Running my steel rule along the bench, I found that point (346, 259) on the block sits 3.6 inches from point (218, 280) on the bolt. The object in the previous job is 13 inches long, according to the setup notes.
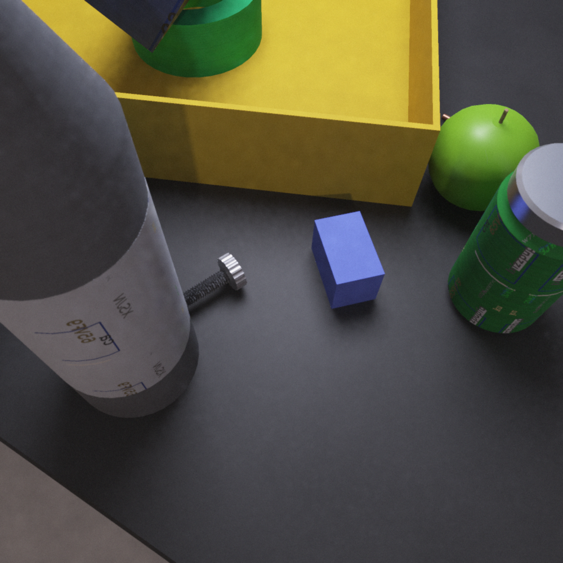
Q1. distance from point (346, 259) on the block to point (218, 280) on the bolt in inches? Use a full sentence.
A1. In the real scene, point (346, 259) on the block and point (218, 280) on the bolt are separated by 3.6 inches, point to point.

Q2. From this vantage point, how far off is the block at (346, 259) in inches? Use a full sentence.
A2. The z-distance from the camera to the block at (346, 259) is 14.1 inches.

